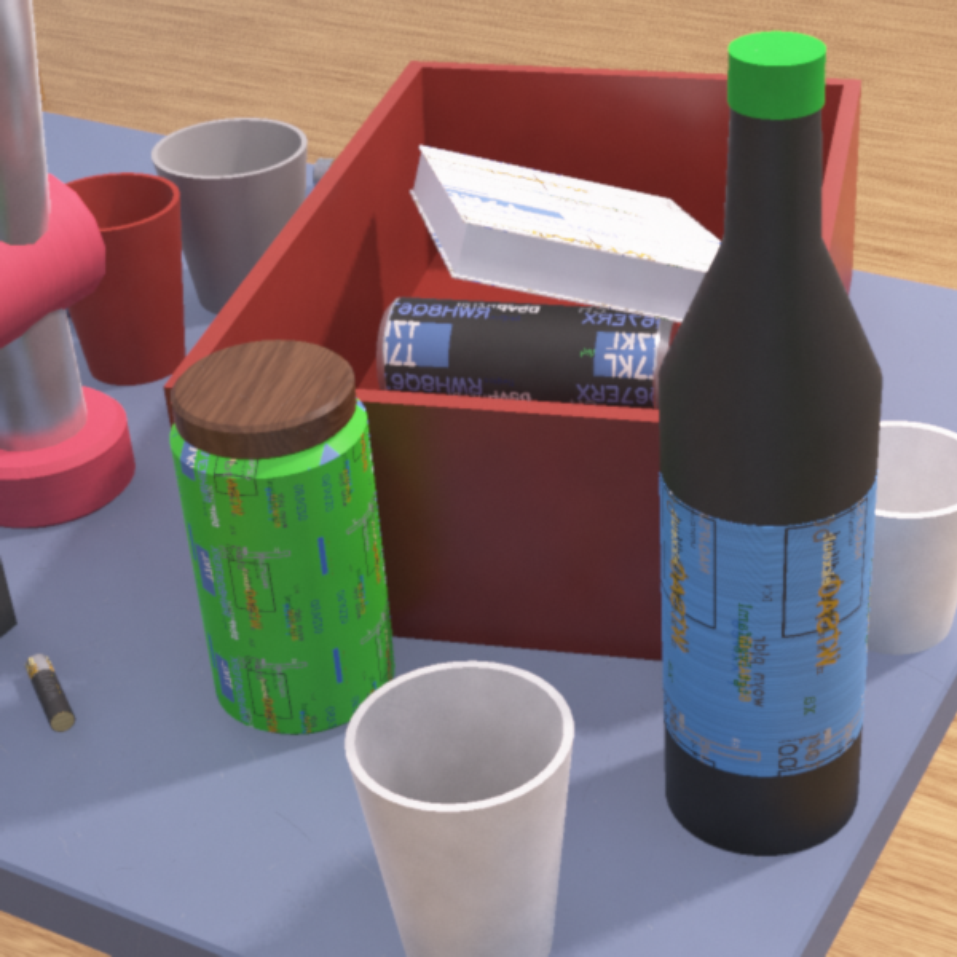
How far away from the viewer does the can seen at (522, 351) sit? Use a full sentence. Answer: Relative to the camera, the can seen at (522, 351) sits at a depth of 84.1 cm.
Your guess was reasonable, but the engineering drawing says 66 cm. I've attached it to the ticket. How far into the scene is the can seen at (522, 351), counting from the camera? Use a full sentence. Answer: The depth of the can seen at (522, 351) is 66 cm.
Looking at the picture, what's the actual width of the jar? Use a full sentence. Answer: Measured across, the jar comes to 5.7 cm.
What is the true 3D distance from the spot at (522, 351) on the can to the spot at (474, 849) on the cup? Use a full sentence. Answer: Measured point to point, the spot at (522, 351) on the can and the spot at (474, 849) on the cup are 23.5 cm apart.
